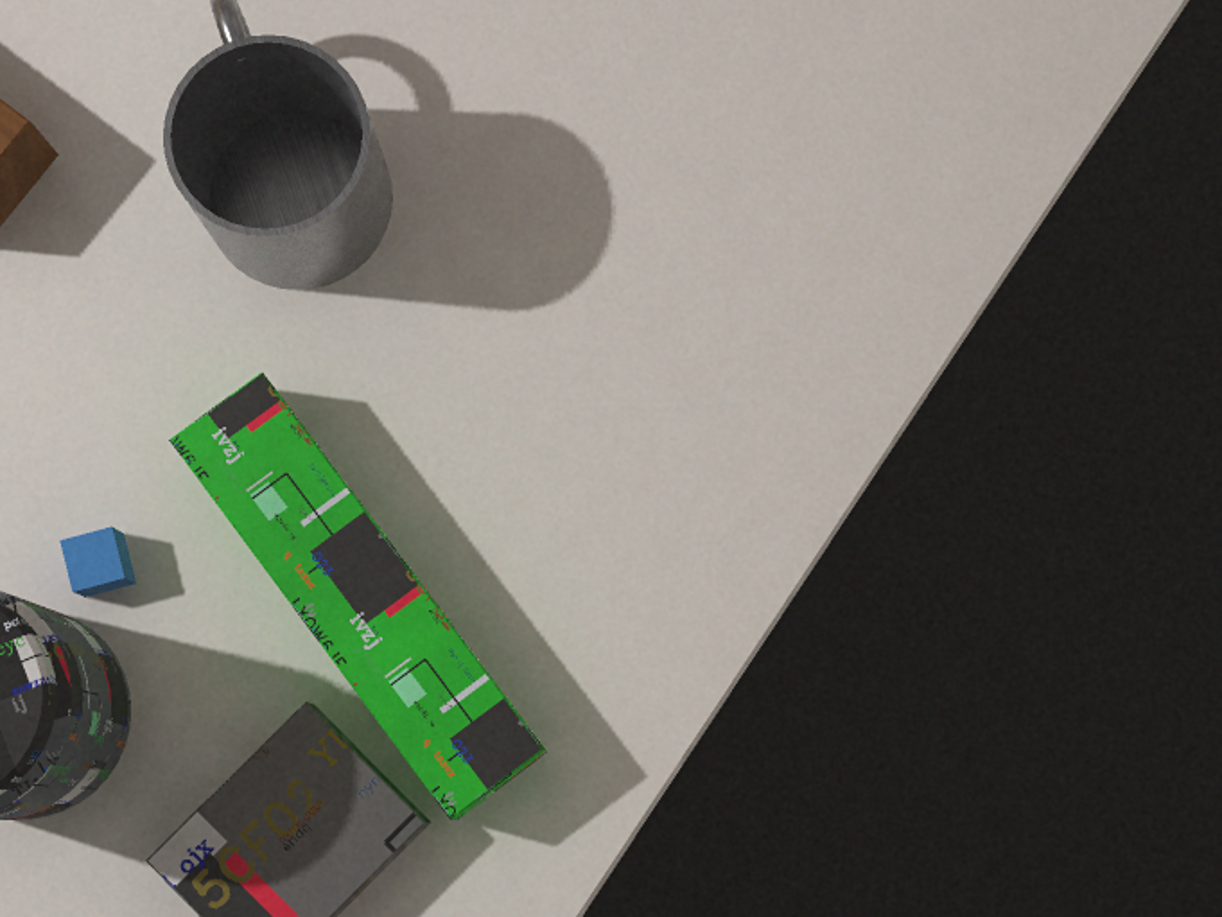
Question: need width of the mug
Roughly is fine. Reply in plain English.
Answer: About 10 cm.

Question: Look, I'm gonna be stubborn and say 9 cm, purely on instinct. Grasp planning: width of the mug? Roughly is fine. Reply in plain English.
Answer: I'd estimate 10 cm.

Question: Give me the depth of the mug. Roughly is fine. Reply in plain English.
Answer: I'd say 94 cm.

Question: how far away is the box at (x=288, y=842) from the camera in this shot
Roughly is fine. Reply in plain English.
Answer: Its depth is about 88 cm.

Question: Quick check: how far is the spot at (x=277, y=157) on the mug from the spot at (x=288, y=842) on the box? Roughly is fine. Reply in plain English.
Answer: I'd say 29 cm.

